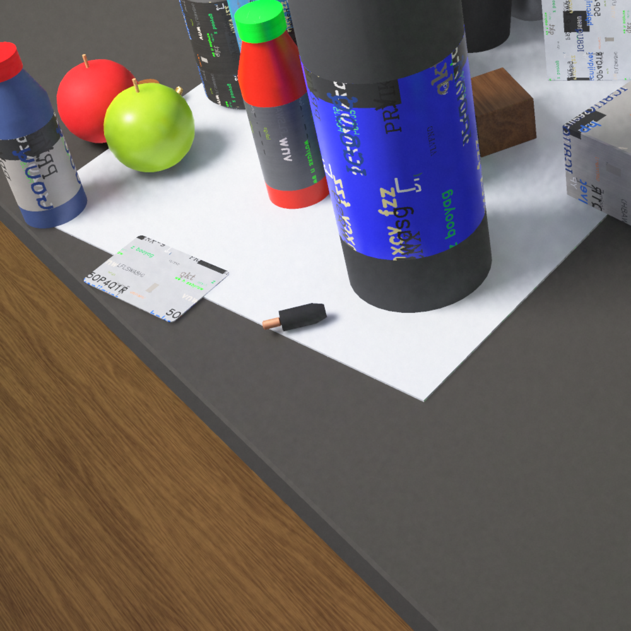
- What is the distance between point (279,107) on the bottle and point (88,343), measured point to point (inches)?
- 42.6 inches
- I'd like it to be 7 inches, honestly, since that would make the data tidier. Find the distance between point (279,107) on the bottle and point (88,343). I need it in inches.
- 42.6 inches
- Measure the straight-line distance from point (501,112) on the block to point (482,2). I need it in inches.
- 5.1 inches
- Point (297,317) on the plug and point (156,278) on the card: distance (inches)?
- 4.6 inches
